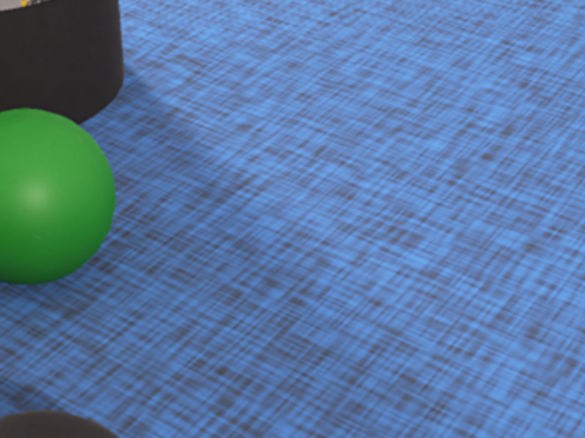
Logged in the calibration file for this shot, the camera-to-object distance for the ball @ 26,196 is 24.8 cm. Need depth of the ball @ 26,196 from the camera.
24.8 cm
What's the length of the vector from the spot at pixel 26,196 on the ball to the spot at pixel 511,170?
13.1 cm
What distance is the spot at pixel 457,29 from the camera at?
38 cm
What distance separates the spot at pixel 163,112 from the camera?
33.7 cm
